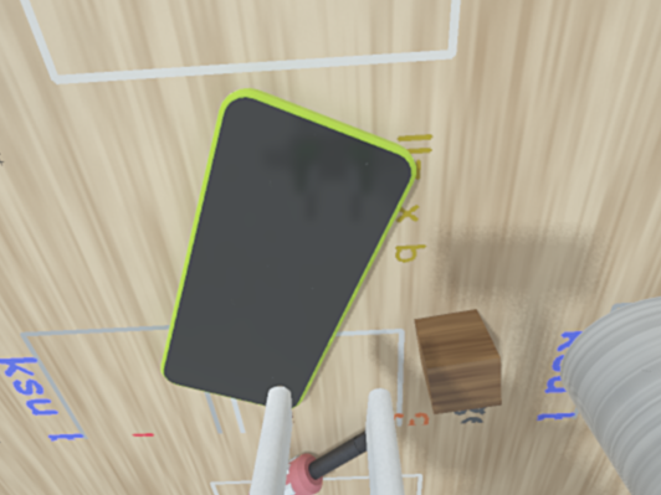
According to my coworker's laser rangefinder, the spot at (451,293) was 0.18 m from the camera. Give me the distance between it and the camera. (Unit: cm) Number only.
18
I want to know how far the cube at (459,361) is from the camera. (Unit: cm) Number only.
16.1
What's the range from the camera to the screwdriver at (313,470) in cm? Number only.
23.1
